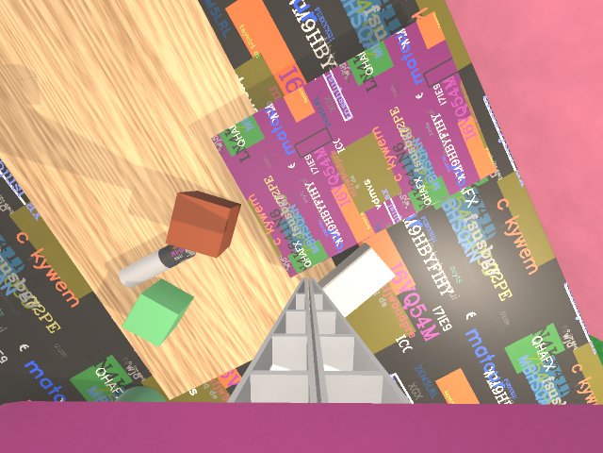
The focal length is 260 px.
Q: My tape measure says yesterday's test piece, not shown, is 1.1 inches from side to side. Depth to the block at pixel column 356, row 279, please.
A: The block at pixel column 356, row 279 sits about 9.8 inches away.
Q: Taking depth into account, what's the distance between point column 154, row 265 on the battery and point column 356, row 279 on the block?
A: Roughly 7.5 inches.
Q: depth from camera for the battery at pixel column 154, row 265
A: Estimated at 9.7 inches.
